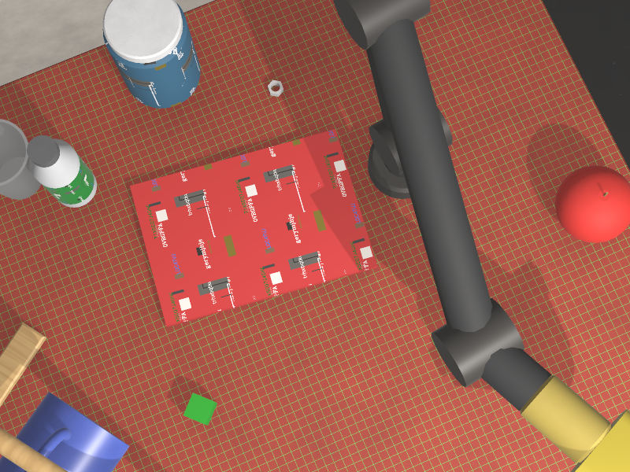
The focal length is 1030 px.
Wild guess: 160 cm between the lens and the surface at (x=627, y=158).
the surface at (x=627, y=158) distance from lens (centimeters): 193.4
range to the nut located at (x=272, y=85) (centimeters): 119
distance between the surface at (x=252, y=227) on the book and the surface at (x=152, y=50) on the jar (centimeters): 22.7
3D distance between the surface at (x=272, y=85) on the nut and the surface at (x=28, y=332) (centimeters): 38.9
